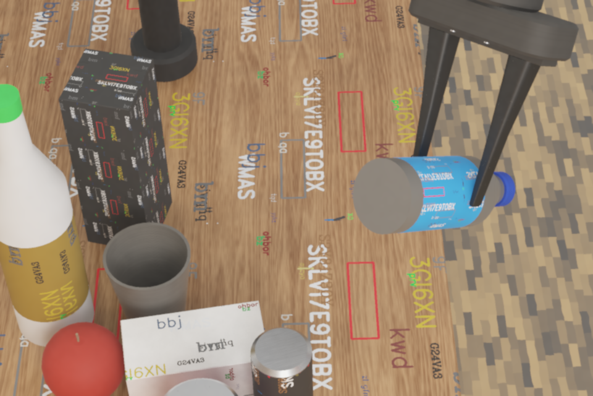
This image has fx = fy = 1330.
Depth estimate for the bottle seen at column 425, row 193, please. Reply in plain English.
Somewhere near 1.019 meters.
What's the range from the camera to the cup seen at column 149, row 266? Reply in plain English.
Roughly 1.326 meters.
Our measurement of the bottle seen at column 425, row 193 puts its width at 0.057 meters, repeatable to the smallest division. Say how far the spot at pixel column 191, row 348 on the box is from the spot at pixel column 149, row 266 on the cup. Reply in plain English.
I get 0.14 meters.
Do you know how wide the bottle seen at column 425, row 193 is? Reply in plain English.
Based on your figure, 0.057 meters.
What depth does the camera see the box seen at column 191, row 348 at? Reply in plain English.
That's 1.21 meters.
